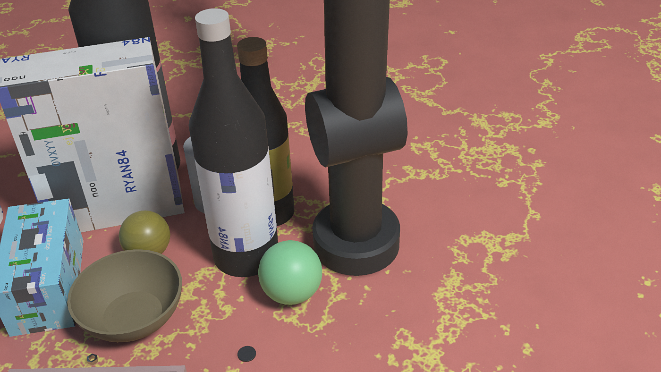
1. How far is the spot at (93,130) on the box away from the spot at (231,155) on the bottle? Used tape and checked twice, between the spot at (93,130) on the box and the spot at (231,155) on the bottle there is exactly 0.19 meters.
0.19 meters
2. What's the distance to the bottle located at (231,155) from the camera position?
approx. 0.744 meters
